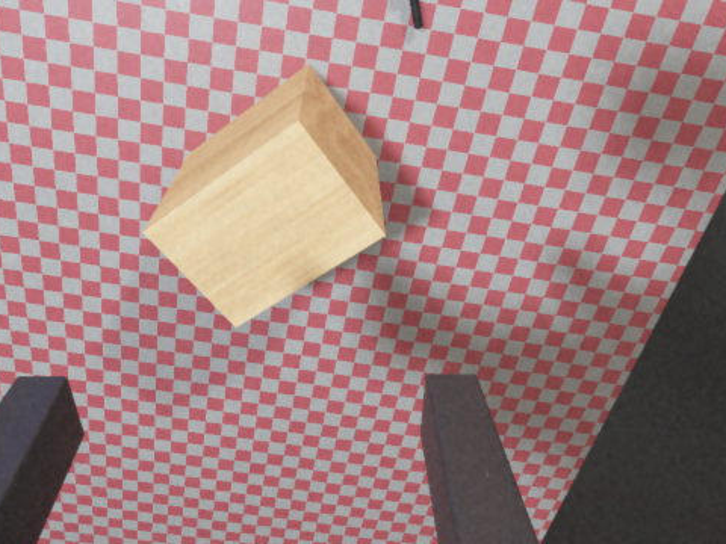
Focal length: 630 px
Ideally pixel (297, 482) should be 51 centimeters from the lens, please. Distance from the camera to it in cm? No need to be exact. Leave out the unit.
42

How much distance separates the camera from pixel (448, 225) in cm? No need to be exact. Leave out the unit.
32

